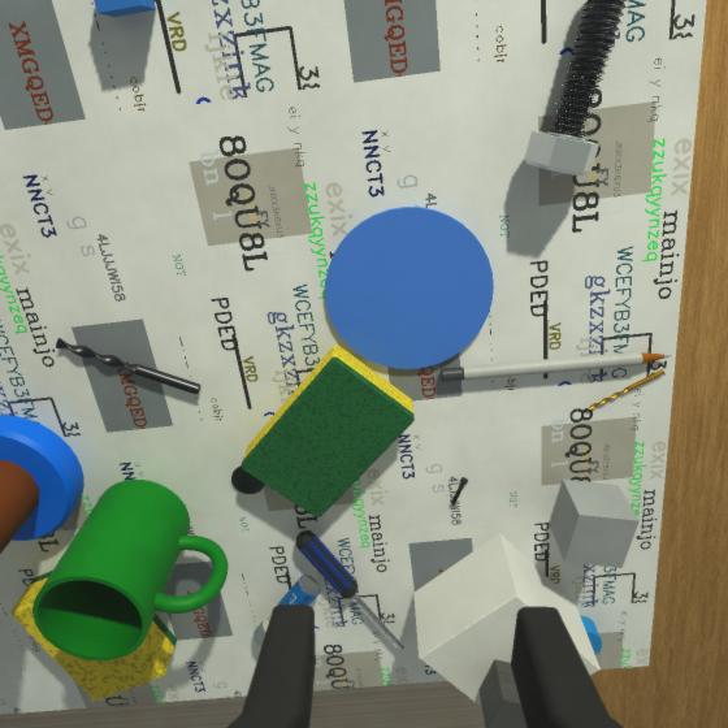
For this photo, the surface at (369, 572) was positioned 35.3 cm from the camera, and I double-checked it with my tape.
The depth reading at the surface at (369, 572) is 35.3 cm.
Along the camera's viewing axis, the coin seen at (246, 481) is 32.7 cm out.
